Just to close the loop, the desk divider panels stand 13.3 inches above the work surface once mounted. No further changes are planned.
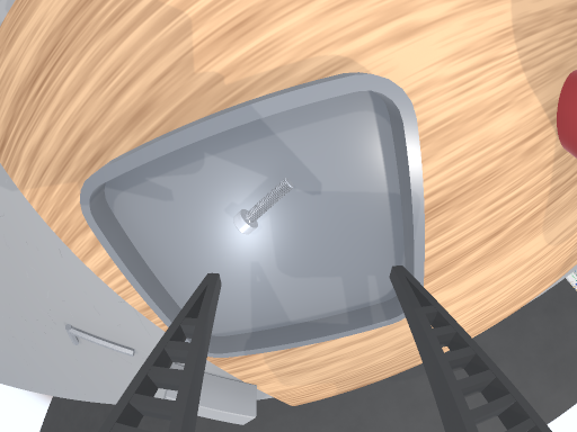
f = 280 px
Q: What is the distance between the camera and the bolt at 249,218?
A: It's 5.1 inches away.
